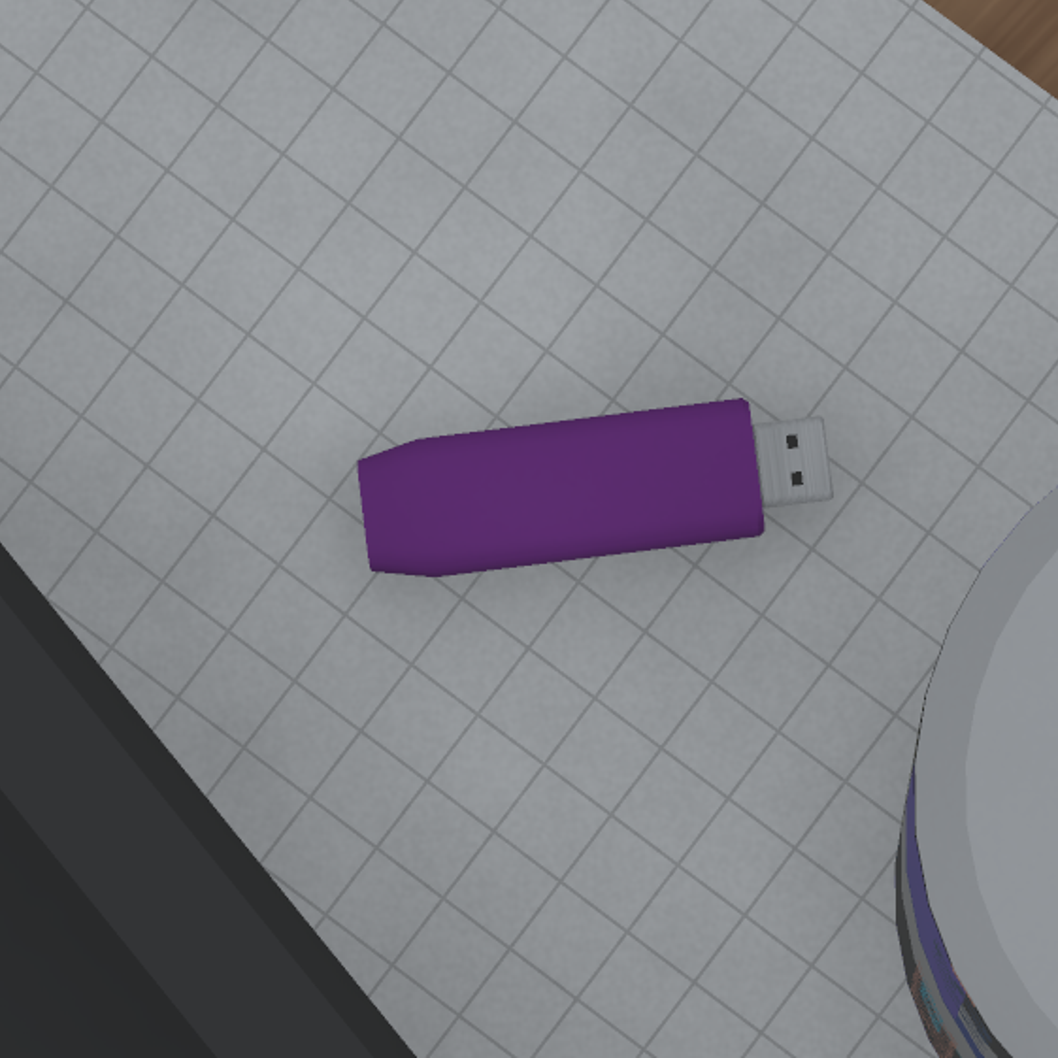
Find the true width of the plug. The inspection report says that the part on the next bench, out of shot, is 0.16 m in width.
0.013 m.
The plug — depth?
0.71 m.
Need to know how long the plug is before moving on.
0.045 m.
